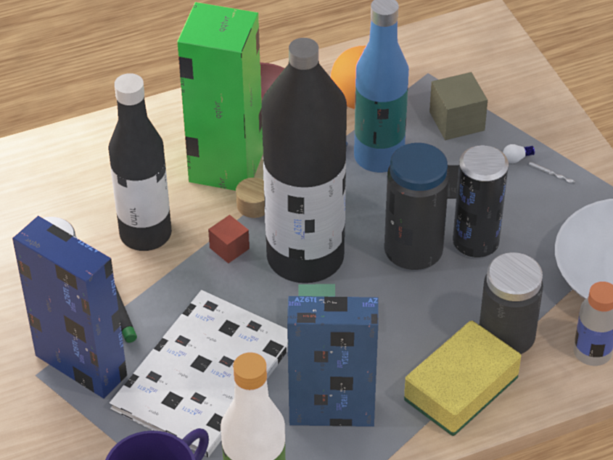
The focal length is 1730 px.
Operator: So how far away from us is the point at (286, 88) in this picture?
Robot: 5.7 feet
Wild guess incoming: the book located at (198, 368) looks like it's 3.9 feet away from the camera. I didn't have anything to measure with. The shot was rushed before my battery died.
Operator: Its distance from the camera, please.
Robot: 6 feet
